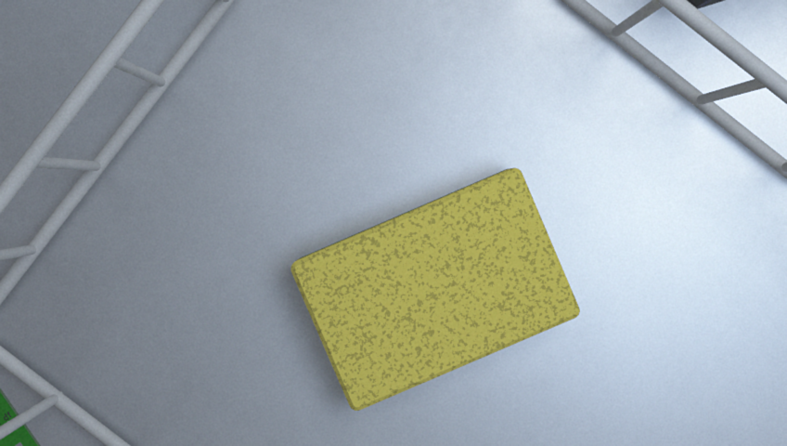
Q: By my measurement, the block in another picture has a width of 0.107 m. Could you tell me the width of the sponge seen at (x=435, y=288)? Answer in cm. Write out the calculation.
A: Depth ≈ 44.7 cm
Edge pixels: (403, 214), (467, 363)
Size in the image = √((467 − 403)² + (363 − 214)²) = 162 px
Focal length ≈ 1000 px
Physical size = depth × size in the image / focal length = 44.7 × 162 / 1000 = 7.2 cm
